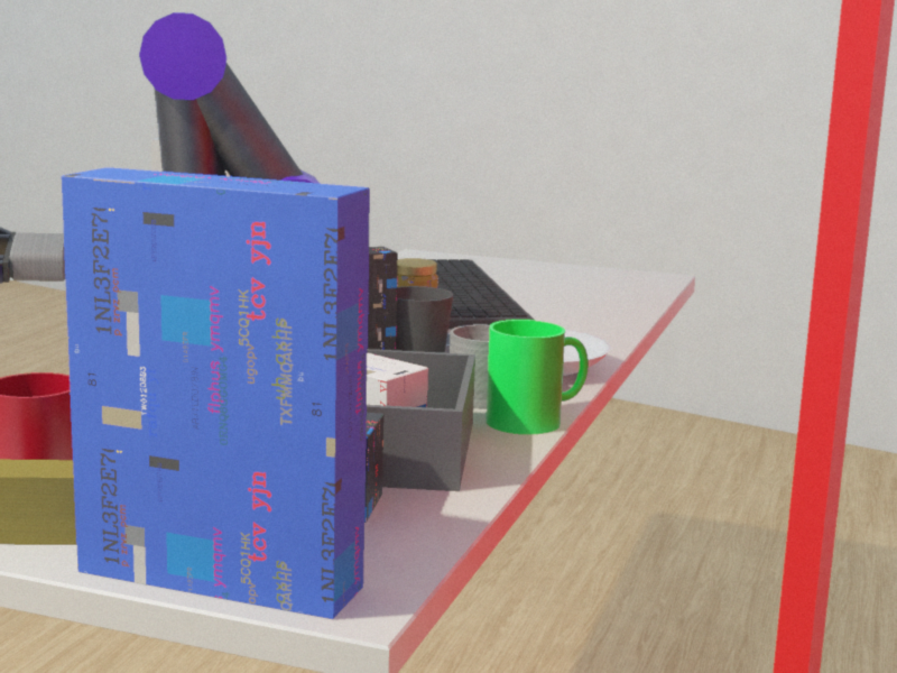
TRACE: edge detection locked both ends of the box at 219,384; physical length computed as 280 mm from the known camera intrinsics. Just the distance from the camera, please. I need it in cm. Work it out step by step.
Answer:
Actual size = 28.0 cm (as stated)
Edge pixels: (209, 596), (216, 176)
Size in the image = sqrt((216 - 209)**2 + (596 - 176)**2) = 420 px
Focal length ~ 1290 px
Depth = focal length * actual size / size in the image = 1290 * 28.0 / 420 = 86.0 cm
